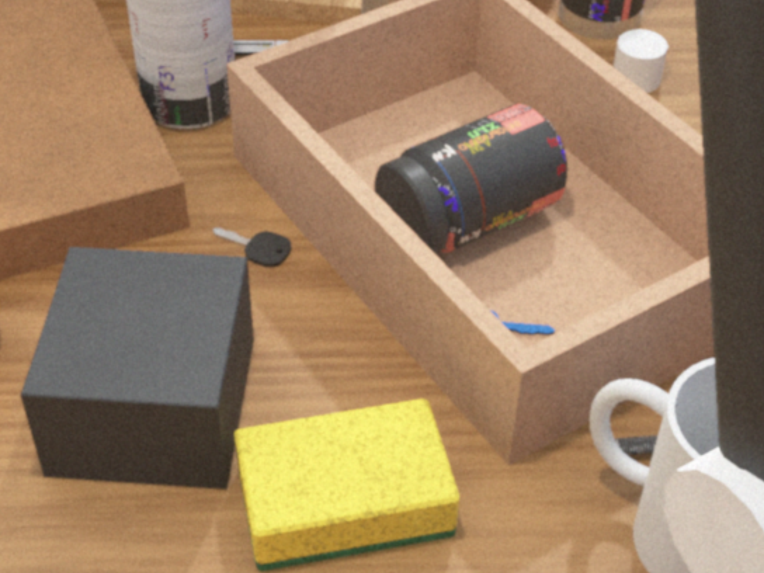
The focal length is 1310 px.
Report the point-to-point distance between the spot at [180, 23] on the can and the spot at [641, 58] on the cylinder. Going straight from the spot at [180, 23] on the can to the spot at [641, 58] on the cylinder covers 12.3 inches.
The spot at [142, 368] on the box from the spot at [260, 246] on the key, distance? The segment joining the spot at [142, 368] on the box and the spot at [260, 246] on the key has a length of 6.9 inches.
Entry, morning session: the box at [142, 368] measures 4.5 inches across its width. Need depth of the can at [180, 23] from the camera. The depth of the can at [180, 23] is 31.6 inches.
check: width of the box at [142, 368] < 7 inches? yes
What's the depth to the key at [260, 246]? The z-distance from the camera to the key at [260, 246] is 30.9 inches.
